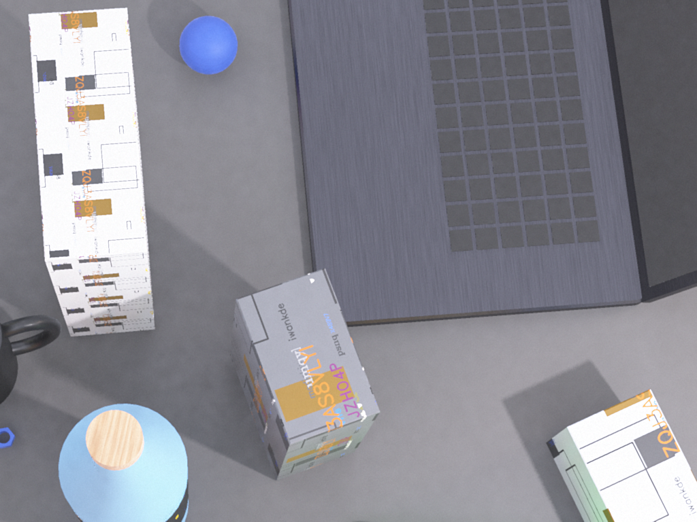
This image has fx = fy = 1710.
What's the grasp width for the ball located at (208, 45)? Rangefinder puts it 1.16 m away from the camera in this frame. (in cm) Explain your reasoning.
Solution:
Distance ~ 116.0 cm (given)
Edges: (180, 45), (237, 45)
Apparent size = 237 - 180 = 57 px
Physical size = distance * apparent size / focal length = 116.0 * 57 / 1710 = 3.9 cm
